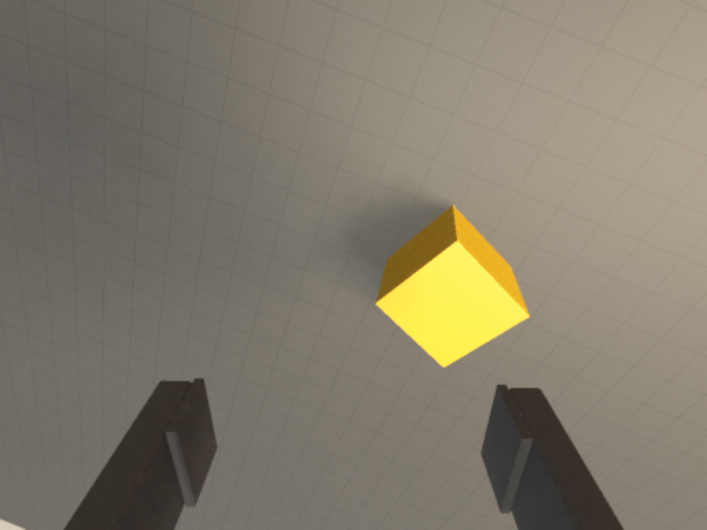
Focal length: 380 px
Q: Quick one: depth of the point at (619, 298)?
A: 175mm.
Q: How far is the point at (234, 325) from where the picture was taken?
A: 226mm.
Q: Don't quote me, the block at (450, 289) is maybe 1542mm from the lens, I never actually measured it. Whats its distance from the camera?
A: 143mm.
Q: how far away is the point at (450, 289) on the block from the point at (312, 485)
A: 217mm.
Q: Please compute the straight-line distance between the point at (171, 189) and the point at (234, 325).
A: 83mm.
